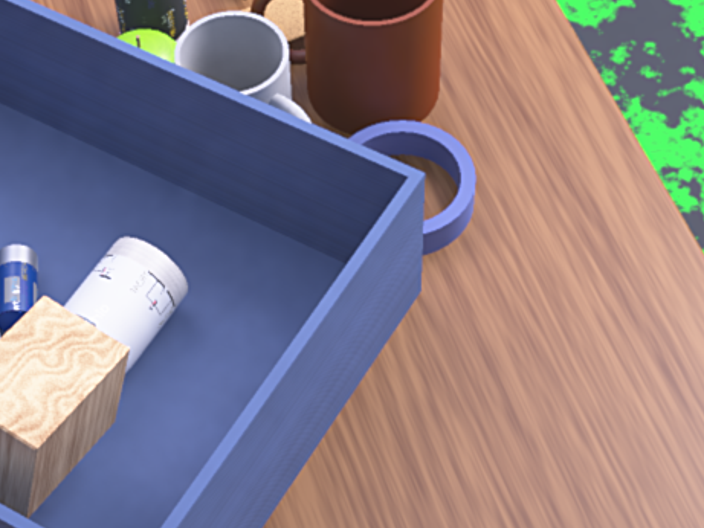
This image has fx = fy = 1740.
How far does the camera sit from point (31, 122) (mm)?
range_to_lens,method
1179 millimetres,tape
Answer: Depth: 1179 millimetres.
